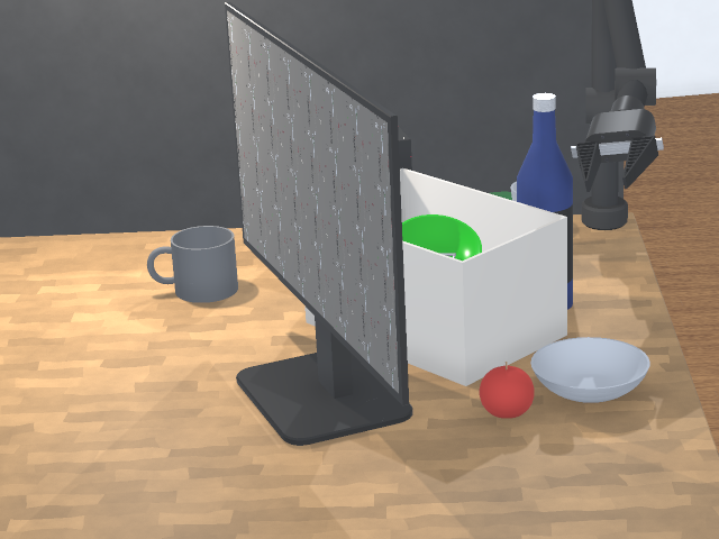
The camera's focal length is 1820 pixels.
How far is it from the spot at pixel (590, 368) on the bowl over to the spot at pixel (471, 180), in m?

0.8 metres

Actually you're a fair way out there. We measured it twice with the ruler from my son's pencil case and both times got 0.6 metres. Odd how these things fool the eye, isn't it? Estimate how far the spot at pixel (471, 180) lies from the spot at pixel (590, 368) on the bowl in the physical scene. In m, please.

0.6 metres

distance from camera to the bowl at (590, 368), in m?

1.8 metres

